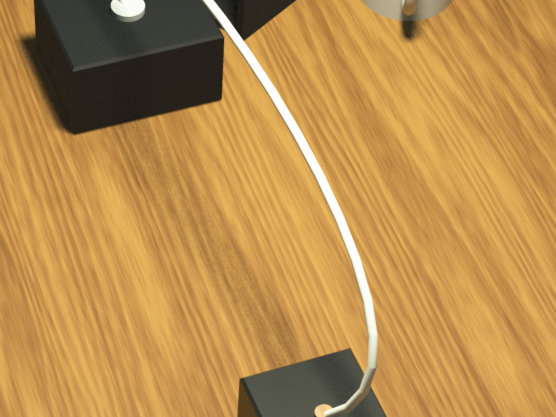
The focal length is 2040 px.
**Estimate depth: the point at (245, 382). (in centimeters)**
128cm

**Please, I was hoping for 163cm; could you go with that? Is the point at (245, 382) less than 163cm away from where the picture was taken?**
yes

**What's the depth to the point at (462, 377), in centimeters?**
135cm

